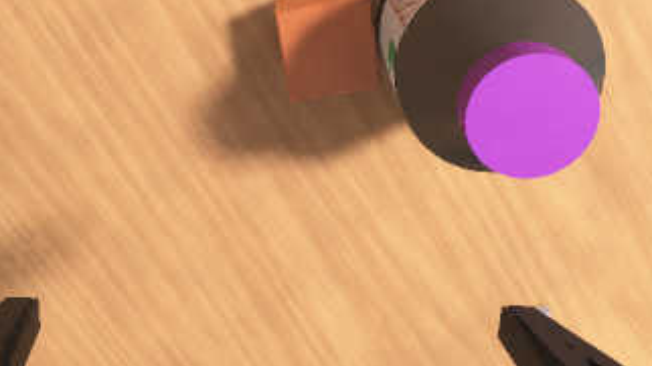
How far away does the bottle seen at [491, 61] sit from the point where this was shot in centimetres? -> 21.5 cm
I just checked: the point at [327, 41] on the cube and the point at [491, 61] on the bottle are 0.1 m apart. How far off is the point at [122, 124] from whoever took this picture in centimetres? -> 36.5 cm
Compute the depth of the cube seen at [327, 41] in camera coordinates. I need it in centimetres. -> 32.1 cm
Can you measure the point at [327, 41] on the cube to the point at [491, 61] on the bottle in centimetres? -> 10 cm
